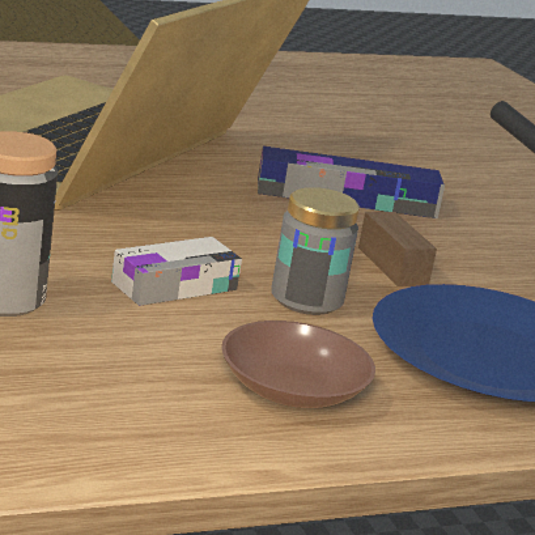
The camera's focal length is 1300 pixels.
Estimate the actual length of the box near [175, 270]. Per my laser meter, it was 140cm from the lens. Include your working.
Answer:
Depth ~ 140.0 cm (your figure)
Edge pixels: (111, 279), (241, 262)
Size in the image = sqrt((241 - 111)**2 + (279 - 262)**2) = 131 px
Real size = depth * size in the image / focal length = 140.0 * 131 / 1300 = 14.1 cm
